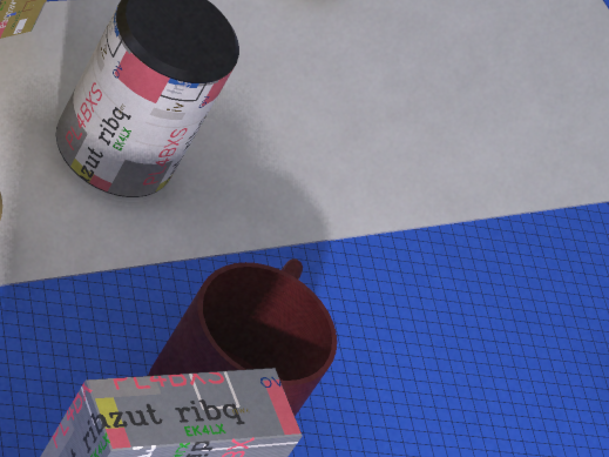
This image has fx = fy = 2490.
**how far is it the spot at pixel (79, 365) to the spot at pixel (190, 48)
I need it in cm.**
18.6 centimetres.

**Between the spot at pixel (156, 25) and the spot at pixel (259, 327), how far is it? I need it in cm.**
17.7 centimetres.

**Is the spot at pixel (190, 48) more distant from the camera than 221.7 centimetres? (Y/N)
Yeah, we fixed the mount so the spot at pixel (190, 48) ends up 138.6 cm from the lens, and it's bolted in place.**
N.

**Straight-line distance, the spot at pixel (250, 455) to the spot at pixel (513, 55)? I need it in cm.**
58.6 centimetres.

